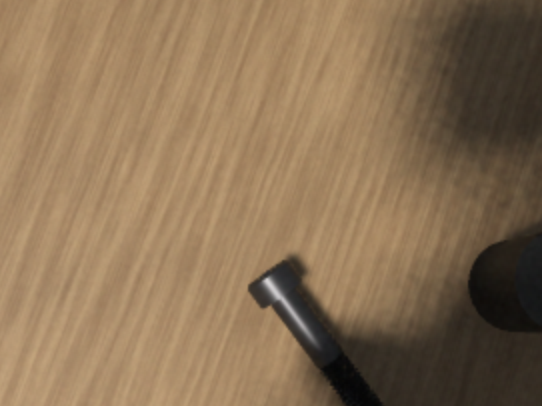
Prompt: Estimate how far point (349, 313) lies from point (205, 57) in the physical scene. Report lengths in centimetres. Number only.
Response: 7.5

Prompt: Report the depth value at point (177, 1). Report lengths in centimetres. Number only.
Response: 19.1

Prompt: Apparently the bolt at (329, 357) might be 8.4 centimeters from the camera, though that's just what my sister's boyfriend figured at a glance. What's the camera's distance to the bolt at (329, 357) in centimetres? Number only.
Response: 17.4

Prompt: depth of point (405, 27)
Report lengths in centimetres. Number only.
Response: 20.1

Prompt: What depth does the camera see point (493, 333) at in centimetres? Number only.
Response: 19.2

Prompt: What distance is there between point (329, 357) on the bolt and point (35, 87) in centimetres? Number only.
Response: 9.9

